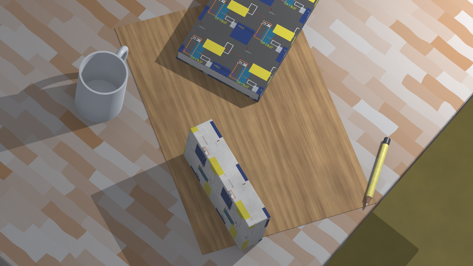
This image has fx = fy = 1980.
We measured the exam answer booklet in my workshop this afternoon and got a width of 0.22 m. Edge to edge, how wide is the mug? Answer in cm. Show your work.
Depth ≈ 292.1 cm
Edge pixels: (78, 79), (126, 86)
Size in the image = √((126 - 78)² + (86 - 79)²) = 49 px
Real size = depth · size in the image / focal length = 292.1 · 49 / 1980 = 7.2 cm
